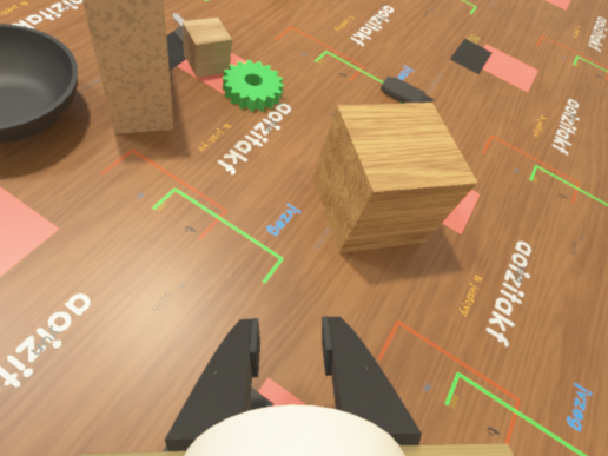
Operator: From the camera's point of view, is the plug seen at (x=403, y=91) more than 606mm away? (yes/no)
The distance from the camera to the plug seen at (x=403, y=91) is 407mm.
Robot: No
